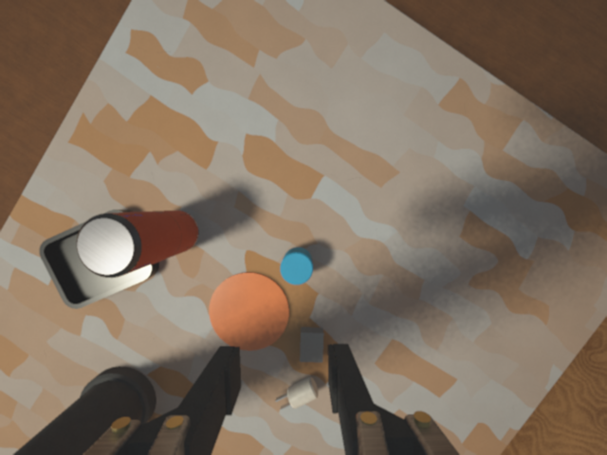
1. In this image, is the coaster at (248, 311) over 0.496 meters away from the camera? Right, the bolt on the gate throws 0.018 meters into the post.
no
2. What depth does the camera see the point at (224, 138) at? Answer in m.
0.357 meters
